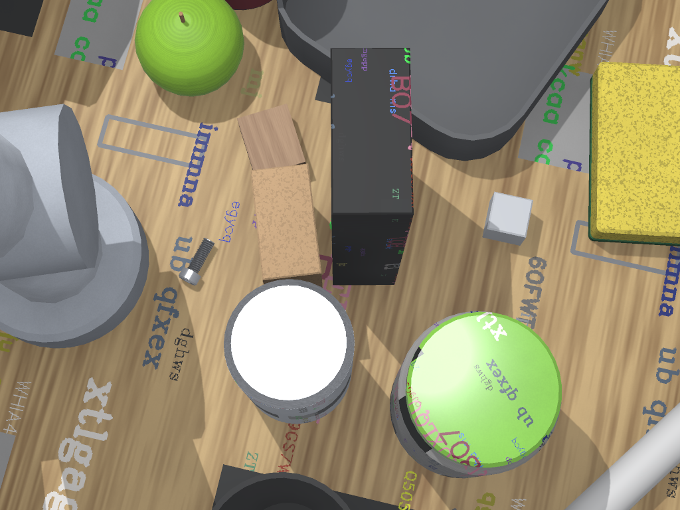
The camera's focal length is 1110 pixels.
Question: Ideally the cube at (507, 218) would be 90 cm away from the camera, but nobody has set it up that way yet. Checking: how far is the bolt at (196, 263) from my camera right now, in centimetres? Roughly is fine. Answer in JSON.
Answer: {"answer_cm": 68}

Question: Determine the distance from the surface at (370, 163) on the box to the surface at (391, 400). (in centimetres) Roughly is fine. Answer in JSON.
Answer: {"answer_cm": 18}

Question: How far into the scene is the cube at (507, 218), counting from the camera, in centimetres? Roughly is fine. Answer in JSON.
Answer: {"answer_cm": 67}

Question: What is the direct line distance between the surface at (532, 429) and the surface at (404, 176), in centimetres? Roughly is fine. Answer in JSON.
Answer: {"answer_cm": 14}

